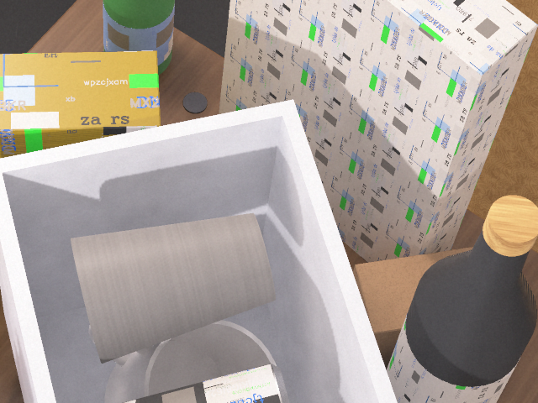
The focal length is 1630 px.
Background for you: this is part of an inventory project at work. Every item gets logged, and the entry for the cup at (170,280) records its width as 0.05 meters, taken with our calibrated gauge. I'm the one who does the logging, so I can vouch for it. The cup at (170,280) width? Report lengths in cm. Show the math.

Actual size ≈ 5.0 cm (given)
There's nothing to calculate: the width is 5.0 cm.
